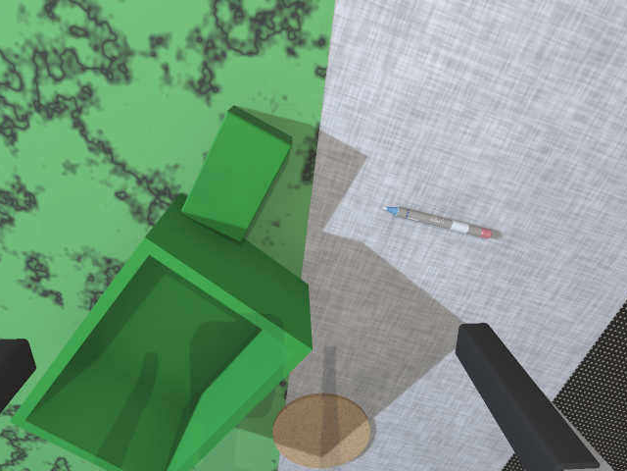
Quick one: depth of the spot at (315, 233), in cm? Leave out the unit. 34
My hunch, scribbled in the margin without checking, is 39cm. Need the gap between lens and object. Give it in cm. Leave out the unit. 34
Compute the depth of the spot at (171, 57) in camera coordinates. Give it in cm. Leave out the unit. 28
